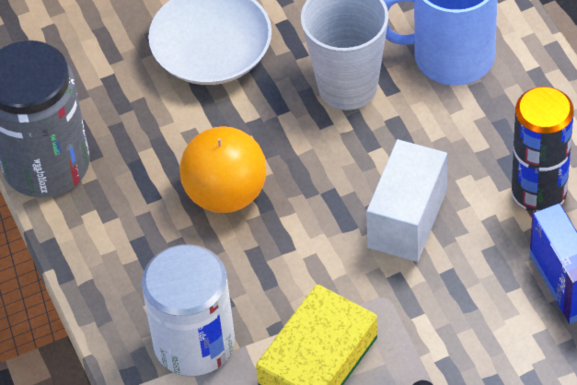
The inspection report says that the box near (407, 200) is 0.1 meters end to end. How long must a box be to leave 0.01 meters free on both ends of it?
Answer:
It works out to 0.12 meters.
